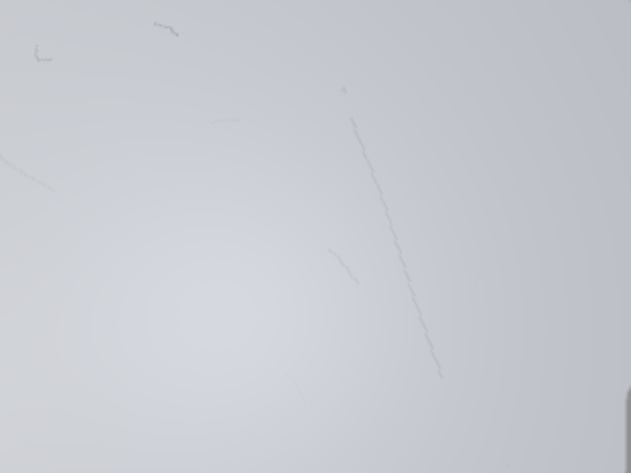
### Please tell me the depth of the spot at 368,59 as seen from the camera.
It's about 154 mm away.

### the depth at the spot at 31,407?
It's about 153 mm away.

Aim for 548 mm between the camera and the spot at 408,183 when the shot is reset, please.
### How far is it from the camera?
The camera is 148 mm from the spot at 408,183.

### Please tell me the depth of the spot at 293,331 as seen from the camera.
Its depth is about 147 mm.

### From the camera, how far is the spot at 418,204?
Around 147 mm.

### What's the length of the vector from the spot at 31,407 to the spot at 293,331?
The distance is about 54 mm.

